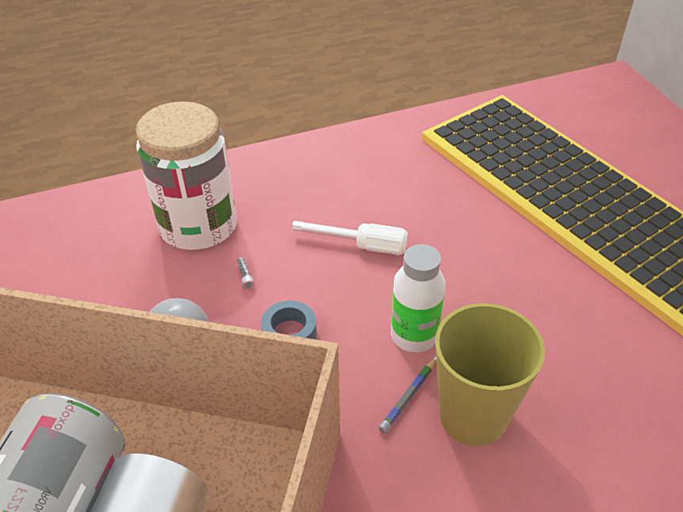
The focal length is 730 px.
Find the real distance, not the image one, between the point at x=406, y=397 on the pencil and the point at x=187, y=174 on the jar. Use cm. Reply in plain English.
The distance is about 28 cm.

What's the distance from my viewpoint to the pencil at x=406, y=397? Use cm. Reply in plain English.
61 cm or so.

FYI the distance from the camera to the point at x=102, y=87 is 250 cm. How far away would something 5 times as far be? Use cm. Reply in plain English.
It works out to 1250 cm.

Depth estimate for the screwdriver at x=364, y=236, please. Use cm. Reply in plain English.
Depth: 77 cm.

